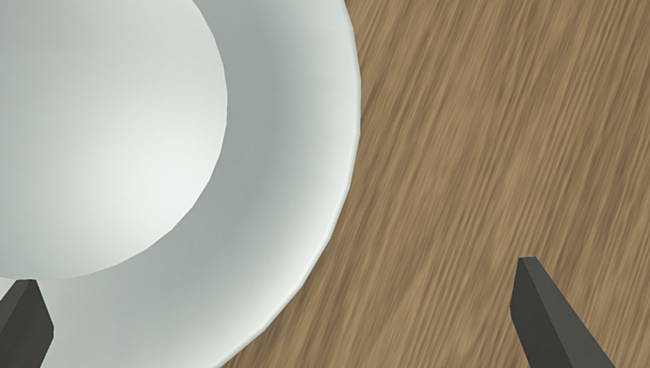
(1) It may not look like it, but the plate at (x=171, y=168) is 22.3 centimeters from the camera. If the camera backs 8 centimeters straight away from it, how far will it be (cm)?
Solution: 30.3 centimeters
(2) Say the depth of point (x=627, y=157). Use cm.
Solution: 26.1 centimeters
